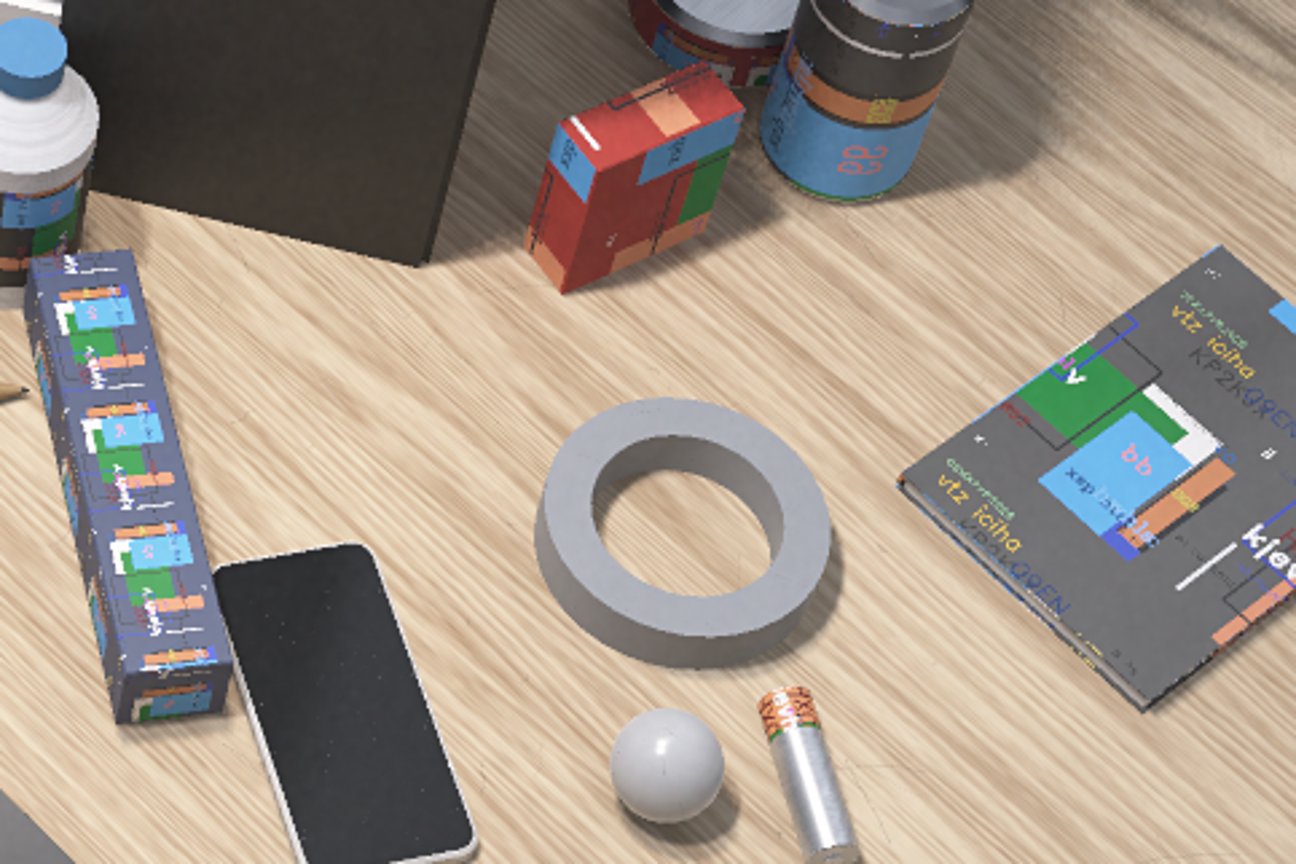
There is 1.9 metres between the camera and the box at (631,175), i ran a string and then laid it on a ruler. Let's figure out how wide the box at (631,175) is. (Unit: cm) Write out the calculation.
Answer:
Distance = 190.0 cm (your figure)
Edges: (531, 221), (737, 130)
Size in pixels = √((737 − 531)² + (221 − 130)²) = 225 px
Focal length ≈ 4370 px
Physical size = distance × size in pixels ÷ focal length = 190.0 × 225 ÷ 4370 = 9.8 cm
